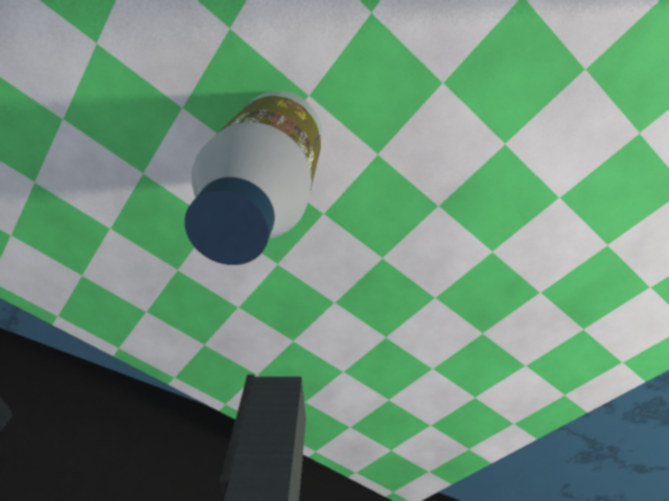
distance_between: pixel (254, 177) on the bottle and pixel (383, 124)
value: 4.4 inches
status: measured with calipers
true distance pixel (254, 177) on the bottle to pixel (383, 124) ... 4.4 inches
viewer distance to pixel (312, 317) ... 12 inches
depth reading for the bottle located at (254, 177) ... 5.6 inches
